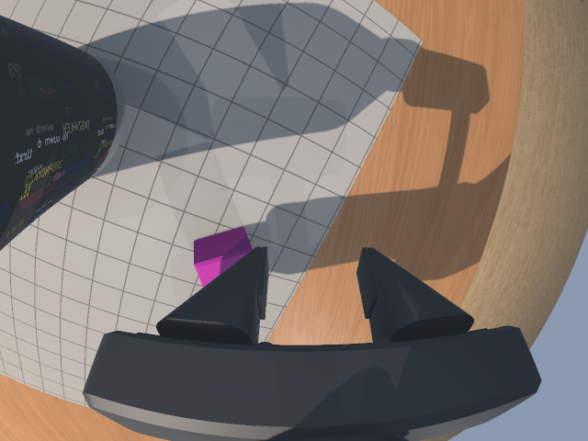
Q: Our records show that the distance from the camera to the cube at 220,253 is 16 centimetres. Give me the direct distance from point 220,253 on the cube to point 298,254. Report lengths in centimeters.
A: roughly 6.8 centimetres
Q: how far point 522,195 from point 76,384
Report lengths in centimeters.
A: roughly 268.8 centimetres
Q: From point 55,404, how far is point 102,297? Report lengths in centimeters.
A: roughly 19.3 centimetres
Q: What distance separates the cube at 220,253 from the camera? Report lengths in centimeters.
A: 16 centimetres
